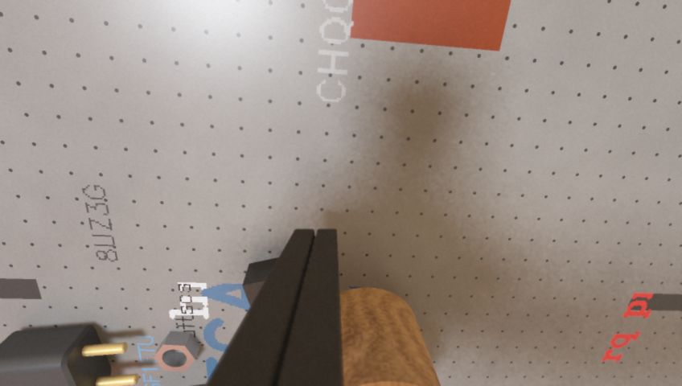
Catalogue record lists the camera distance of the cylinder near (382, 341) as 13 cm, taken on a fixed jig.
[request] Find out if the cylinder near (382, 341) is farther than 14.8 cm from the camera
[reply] No.
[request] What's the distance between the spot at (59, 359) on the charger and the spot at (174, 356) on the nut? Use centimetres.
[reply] 4.3 cm.
